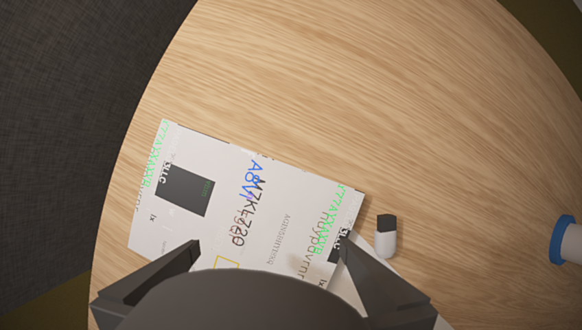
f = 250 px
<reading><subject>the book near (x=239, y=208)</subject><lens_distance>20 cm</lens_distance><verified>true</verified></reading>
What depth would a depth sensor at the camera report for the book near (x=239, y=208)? 20 cm
